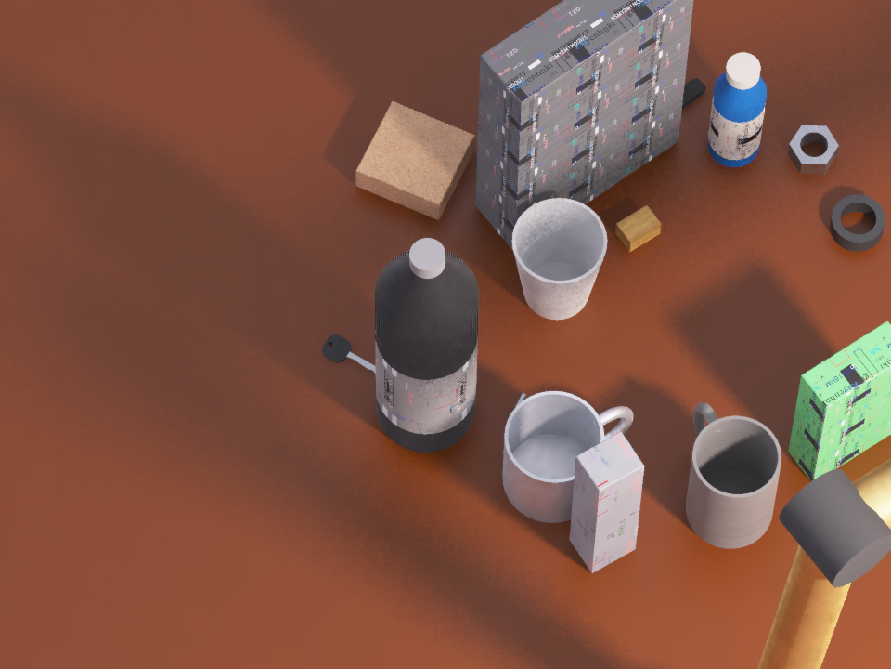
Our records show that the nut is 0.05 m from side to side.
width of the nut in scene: 0.05 m
